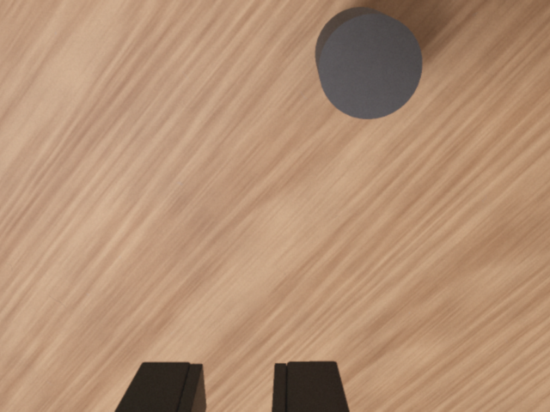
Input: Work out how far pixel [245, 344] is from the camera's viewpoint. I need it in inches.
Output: 11.3
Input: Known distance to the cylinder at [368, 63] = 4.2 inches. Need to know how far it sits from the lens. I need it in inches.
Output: 4.2
